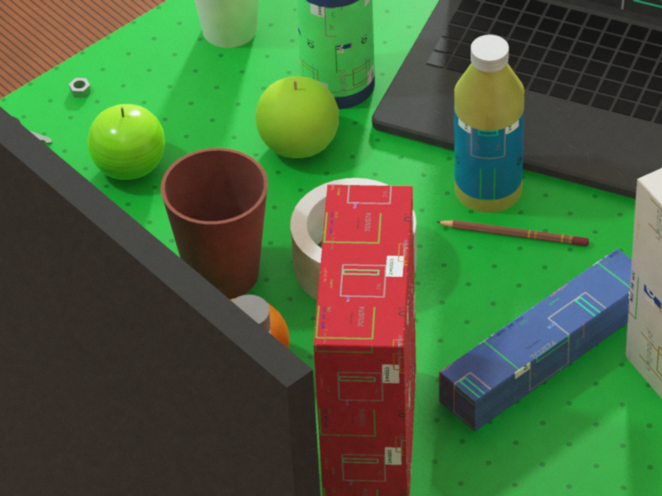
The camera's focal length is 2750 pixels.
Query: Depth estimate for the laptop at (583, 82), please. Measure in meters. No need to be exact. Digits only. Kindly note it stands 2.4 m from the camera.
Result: 2.4
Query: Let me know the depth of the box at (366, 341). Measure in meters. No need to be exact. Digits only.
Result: 1.9
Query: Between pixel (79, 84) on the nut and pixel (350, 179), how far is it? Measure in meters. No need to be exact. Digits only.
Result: 0.3
